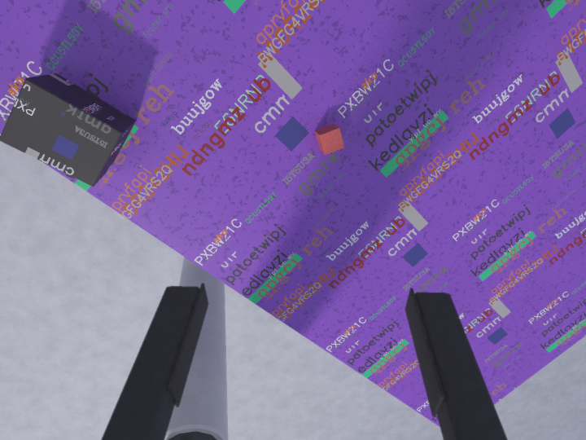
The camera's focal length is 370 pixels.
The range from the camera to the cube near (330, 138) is 31 cm.
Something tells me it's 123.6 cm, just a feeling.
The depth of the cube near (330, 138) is 31 cm.
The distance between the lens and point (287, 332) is 156.3 cm.
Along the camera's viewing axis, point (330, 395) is 177.7 cm out.
